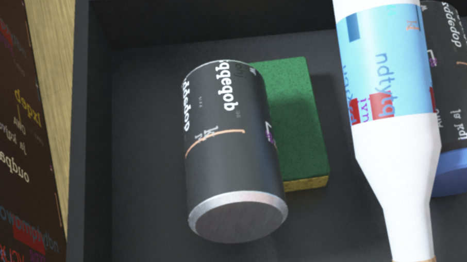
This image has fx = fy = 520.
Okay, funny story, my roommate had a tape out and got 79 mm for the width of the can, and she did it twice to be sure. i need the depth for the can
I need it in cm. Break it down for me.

True size ~ 7.9 cm (from the question)
Edge pixels: (185, 159), (275, 143)
Size in pixels = sqrt((275 - 185)**2 + (159 - 143)**2) = 91 px
Distance from the camera = focal length * true size / size in pixels = 520 * 7.9 / 91 = 45.1 cm
